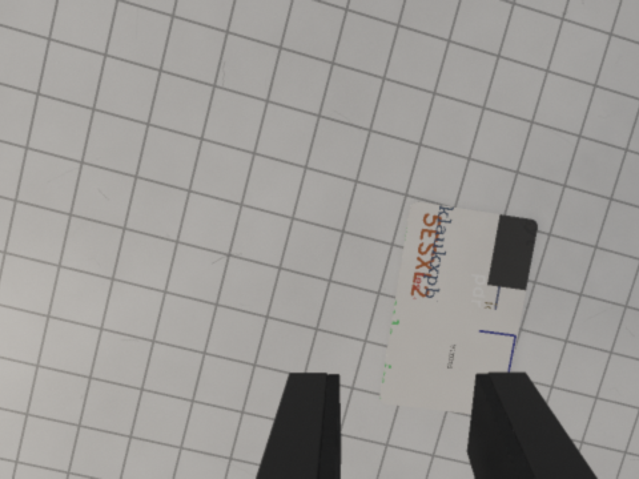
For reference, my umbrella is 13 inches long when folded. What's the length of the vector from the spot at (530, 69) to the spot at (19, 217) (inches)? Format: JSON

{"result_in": 8.3}

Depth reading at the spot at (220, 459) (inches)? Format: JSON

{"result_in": 7.3}

